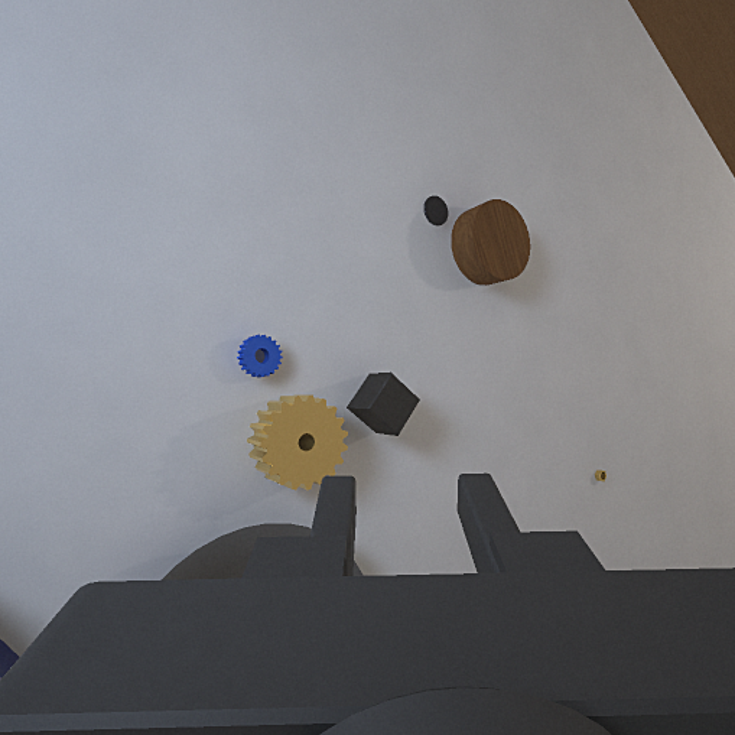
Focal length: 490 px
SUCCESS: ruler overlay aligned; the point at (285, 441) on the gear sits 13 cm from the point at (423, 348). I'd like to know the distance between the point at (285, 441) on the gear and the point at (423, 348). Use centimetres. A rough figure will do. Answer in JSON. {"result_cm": 13}
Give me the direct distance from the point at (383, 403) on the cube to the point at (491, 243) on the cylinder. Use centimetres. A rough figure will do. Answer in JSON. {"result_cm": 15}
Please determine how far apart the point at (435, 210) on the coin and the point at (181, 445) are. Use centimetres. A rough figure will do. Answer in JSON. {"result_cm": 24}
